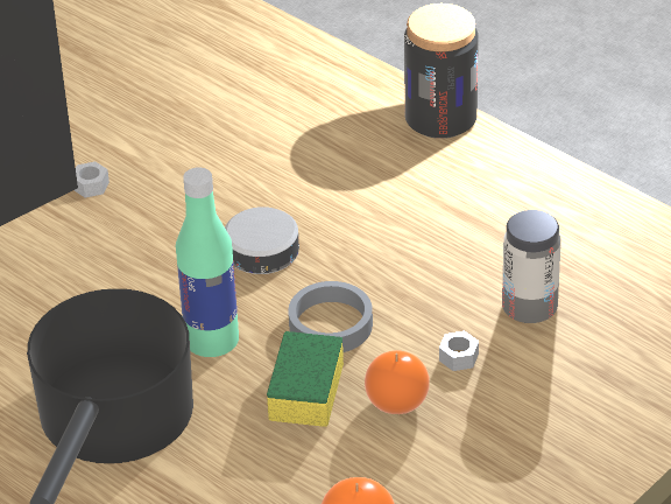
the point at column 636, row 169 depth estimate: 3.7 m
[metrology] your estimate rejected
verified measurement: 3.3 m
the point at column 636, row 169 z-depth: 3.3 m
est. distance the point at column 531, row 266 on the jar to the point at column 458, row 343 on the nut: 0.1 m
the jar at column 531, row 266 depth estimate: 2.2 m
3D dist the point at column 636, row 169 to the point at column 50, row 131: 1.3 m
